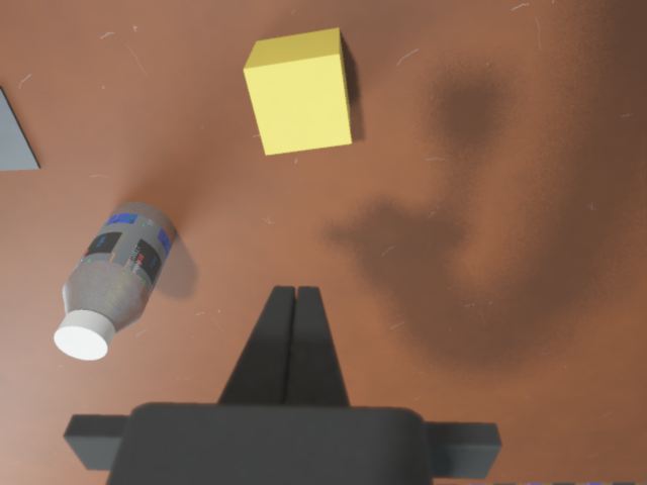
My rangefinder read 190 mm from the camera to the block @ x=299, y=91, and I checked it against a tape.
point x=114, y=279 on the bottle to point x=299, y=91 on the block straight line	123 mm.
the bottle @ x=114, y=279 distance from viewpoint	225 mm.
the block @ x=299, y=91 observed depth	190 mm.
